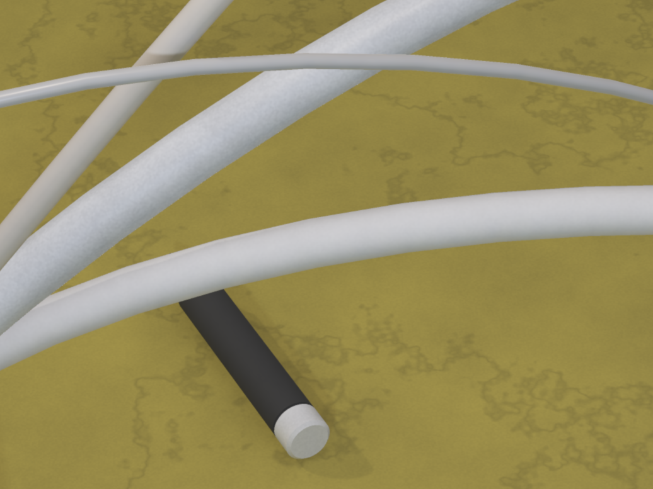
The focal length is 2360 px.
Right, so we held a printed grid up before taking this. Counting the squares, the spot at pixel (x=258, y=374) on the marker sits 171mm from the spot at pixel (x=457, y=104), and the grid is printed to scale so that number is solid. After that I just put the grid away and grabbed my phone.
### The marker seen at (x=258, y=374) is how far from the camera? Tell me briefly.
Depth: 693mm.

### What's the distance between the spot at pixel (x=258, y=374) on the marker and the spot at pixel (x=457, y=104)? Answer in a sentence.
No need to estimate: it's 171mm.

